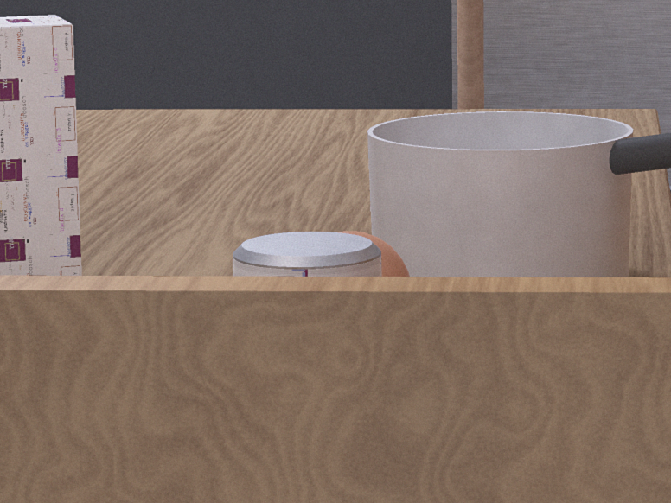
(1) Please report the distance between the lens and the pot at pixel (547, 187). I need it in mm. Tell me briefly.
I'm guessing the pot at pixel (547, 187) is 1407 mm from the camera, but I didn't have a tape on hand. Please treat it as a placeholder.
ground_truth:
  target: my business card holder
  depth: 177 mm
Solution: 1616 mm.
